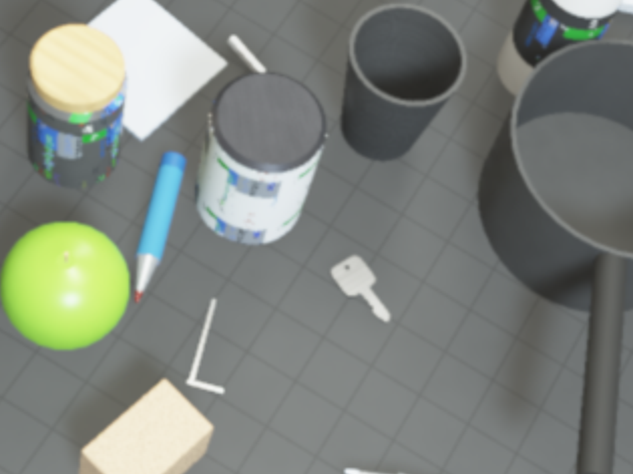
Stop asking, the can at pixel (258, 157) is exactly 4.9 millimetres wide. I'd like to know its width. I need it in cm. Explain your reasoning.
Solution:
4.9 millimetres can't be right, so I'll go by the picture.
Depth ≈ 95.5 cm
Opposite edges: (205, 140), (312, 175)
Size in the image = √((312 − 205)² + (175 − 140)²) = 113 px
Focal length ≈ 1520 px
Physical size = depth × size in the image / focal length = 95.5 × 113 / 1520 = 7.1 cm
